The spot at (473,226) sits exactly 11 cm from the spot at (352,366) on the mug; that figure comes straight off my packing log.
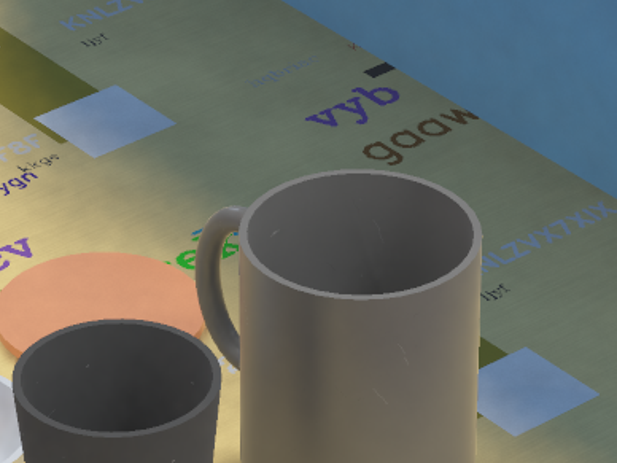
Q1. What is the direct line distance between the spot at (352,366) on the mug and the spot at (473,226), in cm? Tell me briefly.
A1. I'll go with the given 11 cm.

